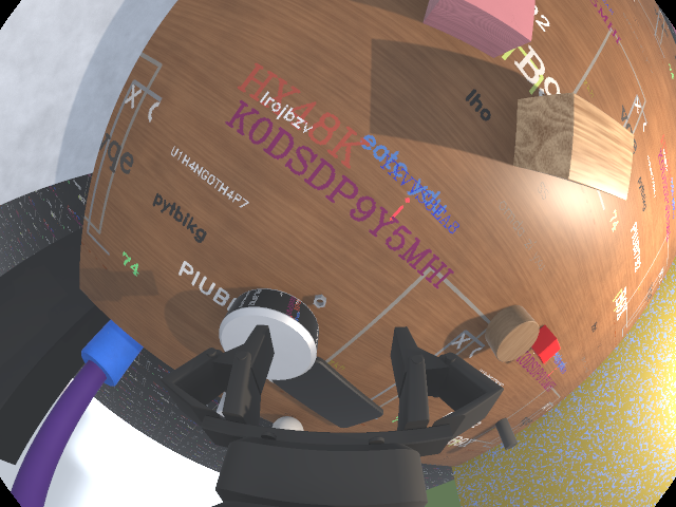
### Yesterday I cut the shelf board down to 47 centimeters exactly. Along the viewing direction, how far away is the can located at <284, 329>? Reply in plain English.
The can located at <284, 329> has a depth from the camera of 17.9 centimeters.

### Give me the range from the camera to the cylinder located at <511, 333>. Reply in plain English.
The cylinder located at <511, 333> has a depth from the camera of 19.1 centimeters.

